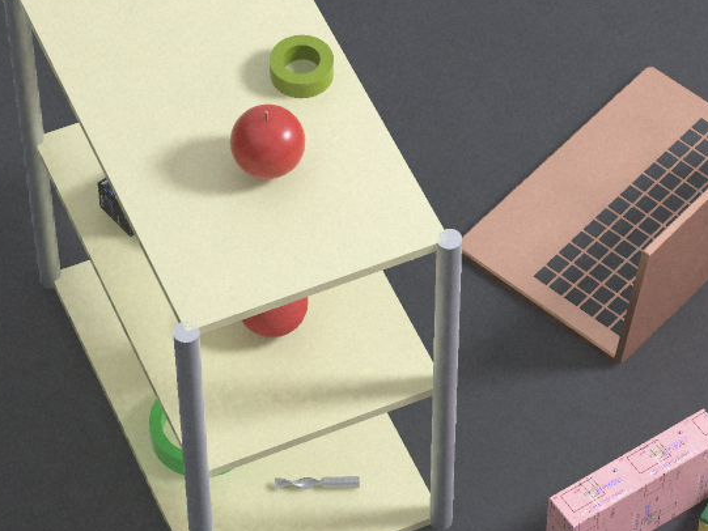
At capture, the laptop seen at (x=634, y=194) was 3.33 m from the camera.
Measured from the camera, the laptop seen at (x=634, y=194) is 3.33 m away.
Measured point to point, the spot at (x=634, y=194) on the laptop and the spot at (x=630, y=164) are 0.04 m apart.
